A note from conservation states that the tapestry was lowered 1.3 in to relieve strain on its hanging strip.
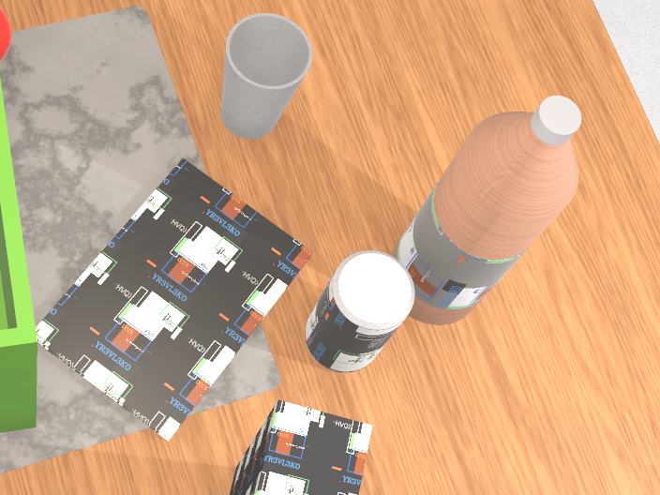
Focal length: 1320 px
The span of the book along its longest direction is 8 in.
